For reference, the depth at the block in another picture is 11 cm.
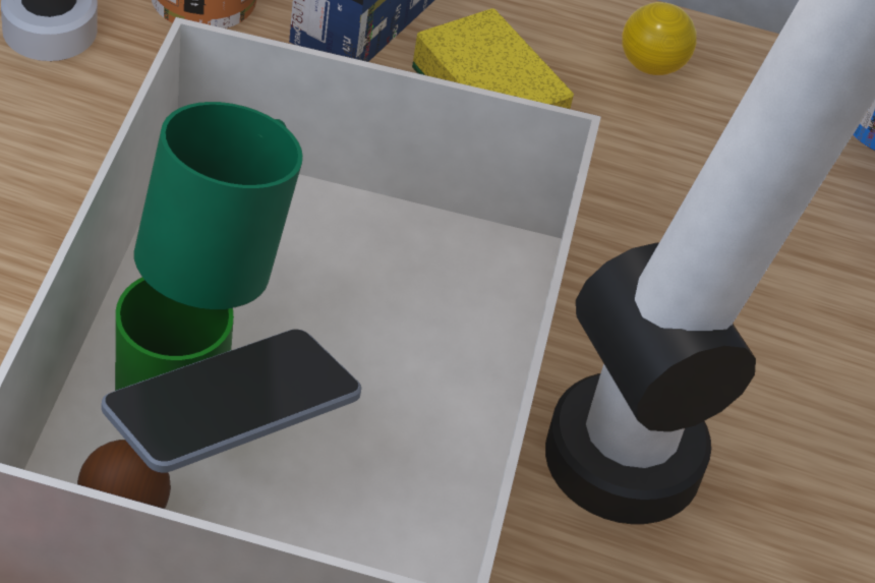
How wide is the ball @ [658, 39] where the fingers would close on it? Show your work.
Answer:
Distance from the camera ≈ 144.0 cm
Endpoints: (633, 64), (685, 13)
Size in the image = √((685 − 633)² + (64 − 13)²) = 73 px
Focal length ≈ 1880 px
Real size = distance from the camera × size in the image ÷ focal length = 144.0 × 73 ÷ 1880 = 5.6 cm
